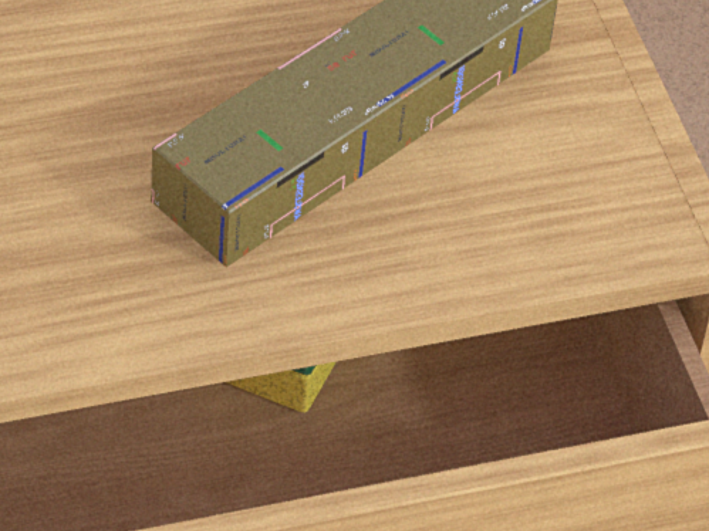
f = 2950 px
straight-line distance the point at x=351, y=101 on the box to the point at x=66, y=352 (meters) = 0.157
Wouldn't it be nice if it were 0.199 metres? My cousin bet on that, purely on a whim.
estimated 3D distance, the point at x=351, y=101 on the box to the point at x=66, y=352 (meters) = 0.157
